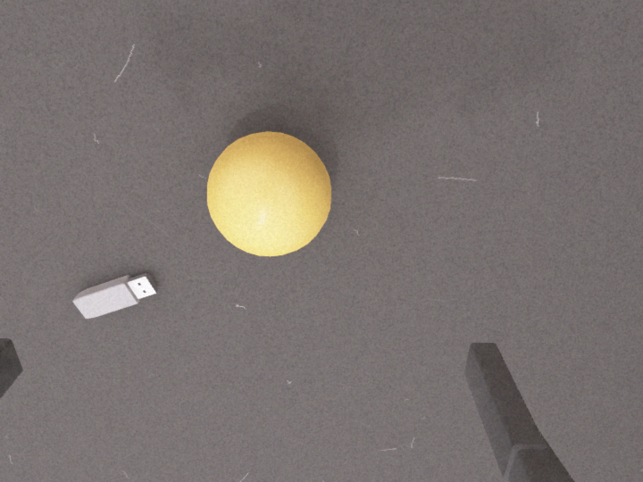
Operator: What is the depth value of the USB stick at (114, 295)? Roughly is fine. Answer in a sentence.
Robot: That's 0.26 m.
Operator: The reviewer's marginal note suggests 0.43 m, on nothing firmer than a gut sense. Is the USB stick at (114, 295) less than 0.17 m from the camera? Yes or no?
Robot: no
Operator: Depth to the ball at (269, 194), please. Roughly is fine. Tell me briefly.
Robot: About 0.18 m.
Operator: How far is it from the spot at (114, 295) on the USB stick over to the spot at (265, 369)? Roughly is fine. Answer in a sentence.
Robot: That's roughly 0.1 m.
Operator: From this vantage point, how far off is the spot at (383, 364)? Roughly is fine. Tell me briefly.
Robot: 0.29 m, roughly.
